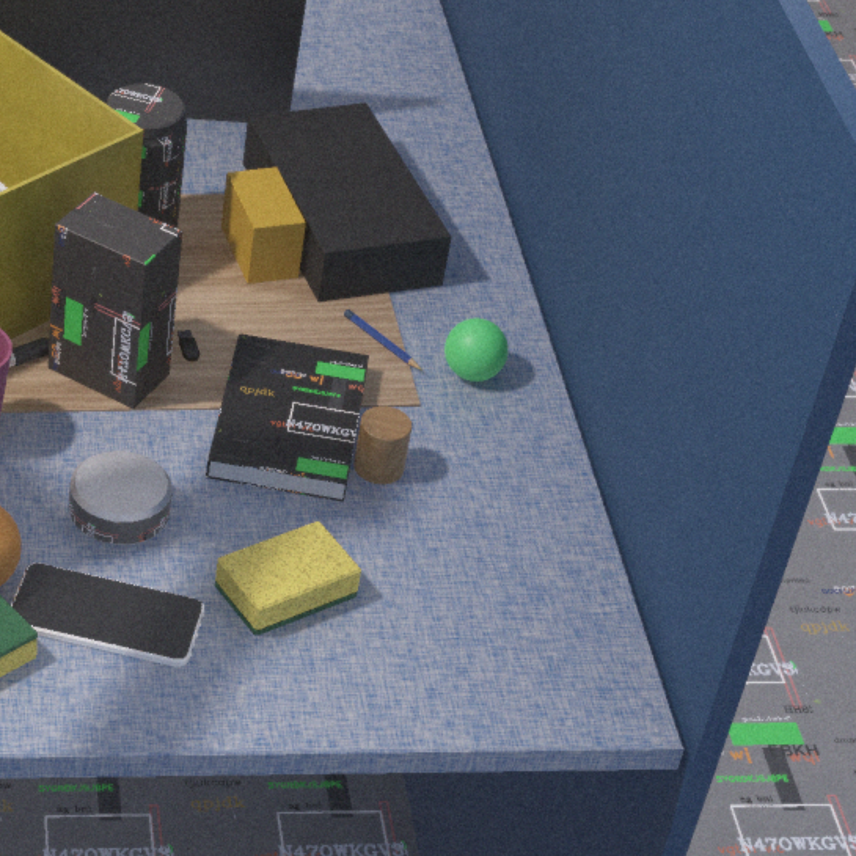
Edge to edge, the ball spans 0.06 m.
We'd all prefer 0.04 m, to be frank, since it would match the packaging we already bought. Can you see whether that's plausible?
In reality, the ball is 0.06 m wide.
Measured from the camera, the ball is 2.04 m away.
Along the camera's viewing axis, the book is 1.99 m out.
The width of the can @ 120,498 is 0.08 m.
